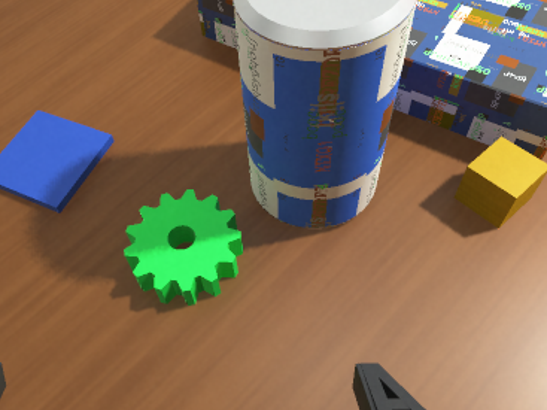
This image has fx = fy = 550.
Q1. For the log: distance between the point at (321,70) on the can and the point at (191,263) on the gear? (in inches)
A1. 4.4

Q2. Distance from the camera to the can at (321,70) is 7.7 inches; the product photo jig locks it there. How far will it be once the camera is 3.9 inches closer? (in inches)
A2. 3.8

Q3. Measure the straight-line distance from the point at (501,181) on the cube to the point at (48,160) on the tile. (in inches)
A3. 9.4

